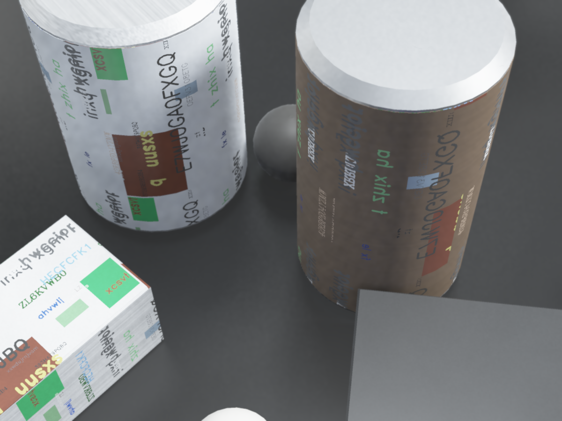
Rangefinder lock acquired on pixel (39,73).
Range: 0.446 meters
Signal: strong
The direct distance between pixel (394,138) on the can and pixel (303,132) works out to 0.04 meters.
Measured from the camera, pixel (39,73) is 0.446 meters away.
